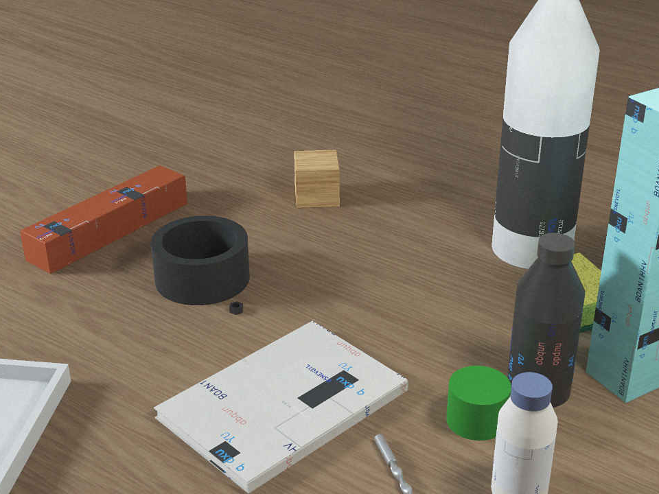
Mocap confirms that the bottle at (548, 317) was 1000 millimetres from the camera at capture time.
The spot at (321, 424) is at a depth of 1022 millimetres.
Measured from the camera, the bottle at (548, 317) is 1000 millimetres away.
